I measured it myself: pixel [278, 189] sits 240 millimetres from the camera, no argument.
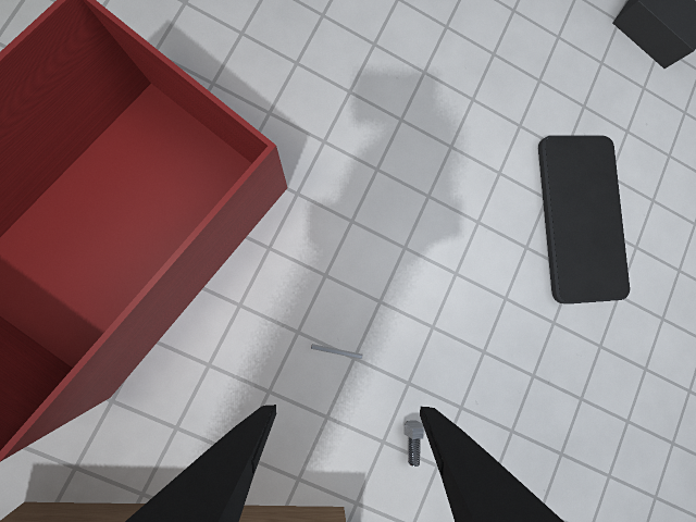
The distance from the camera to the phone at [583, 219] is 282 millimetres.
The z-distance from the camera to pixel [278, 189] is 240 millimetres.
